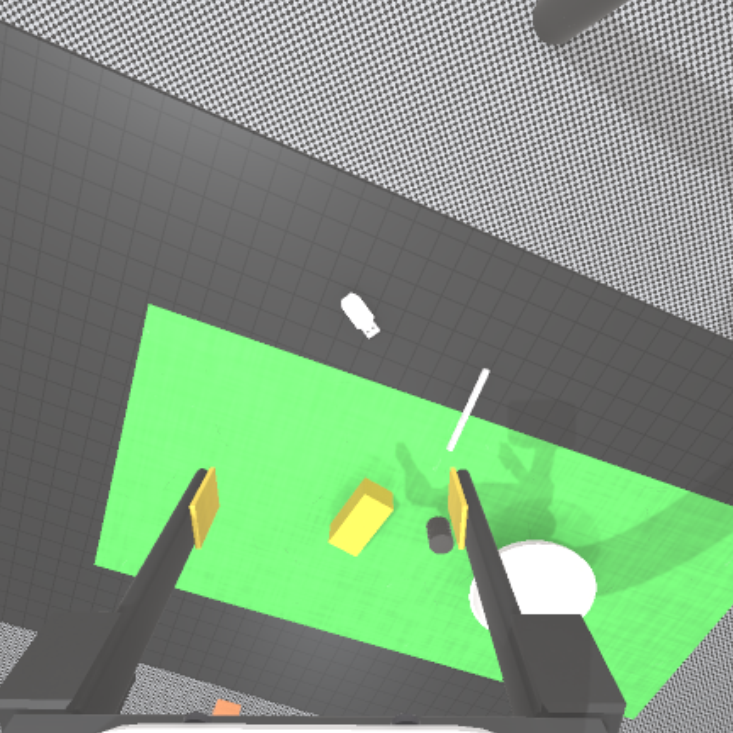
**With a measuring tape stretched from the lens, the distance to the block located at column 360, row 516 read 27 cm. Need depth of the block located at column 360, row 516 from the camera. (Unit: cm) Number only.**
27

